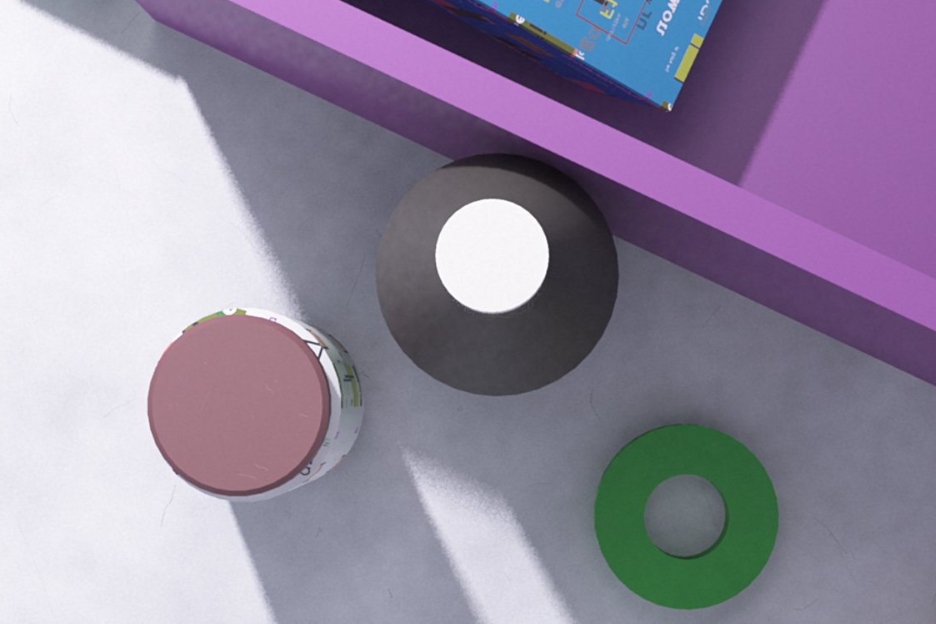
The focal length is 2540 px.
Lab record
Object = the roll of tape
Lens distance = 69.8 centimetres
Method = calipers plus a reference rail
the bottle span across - 5.5 centimetres
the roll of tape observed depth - 69.8 centimetres
